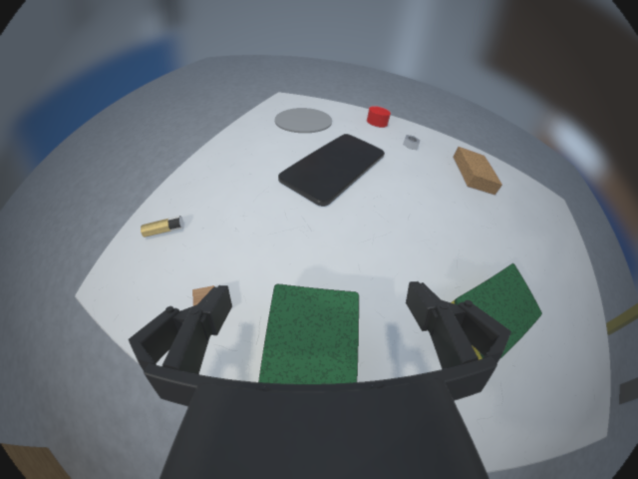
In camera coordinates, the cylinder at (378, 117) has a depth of 14.5 inches.
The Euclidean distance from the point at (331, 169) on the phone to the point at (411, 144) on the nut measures 6.4 inches.
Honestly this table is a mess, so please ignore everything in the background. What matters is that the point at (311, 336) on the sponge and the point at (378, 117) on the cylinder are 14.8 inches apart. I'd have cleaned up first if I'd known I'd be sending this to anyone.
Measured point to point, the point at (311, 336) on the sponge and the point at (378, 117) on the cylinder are 14.8 inches apart.
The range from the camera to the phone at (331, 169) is 11.1 inches.
